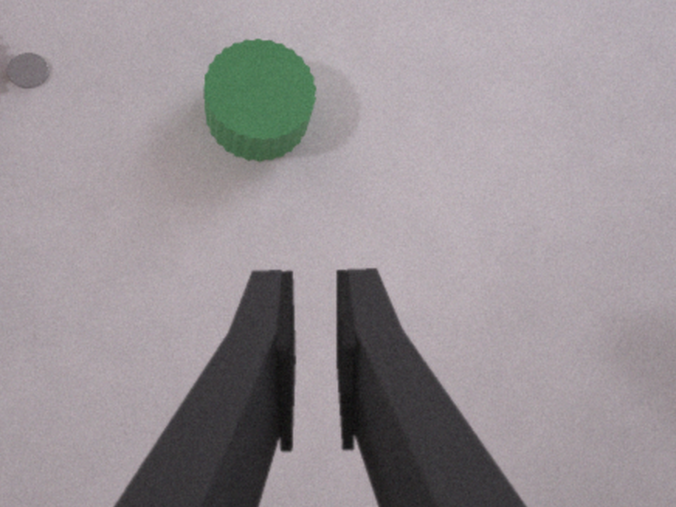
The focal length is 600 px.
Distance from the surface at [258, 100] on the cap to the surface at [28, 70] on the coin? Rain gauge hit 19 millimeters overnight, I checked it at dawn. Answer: 115 millimeters
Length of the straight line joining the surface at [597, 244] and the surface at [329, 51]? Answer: 176 millimeters
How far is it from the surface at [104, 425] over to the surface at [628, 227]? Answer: 279 millimeters
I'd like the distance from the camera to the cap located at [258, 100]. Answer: 273 millimeters
